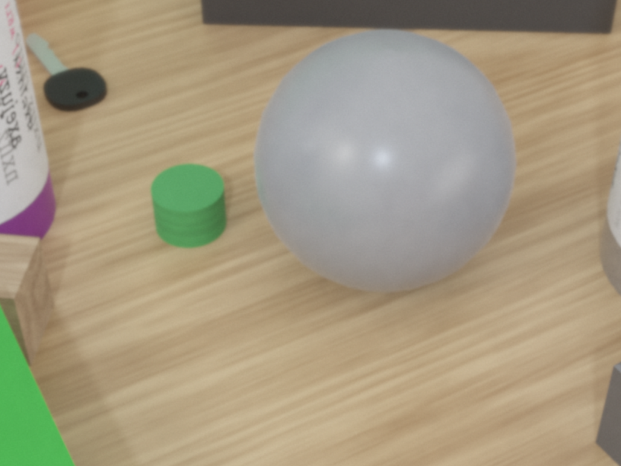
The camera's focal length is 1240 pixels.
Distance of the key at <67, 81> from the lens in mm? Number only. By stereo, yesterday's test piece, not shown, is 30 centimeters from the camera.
402
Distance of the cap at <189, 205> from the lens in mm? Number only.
340
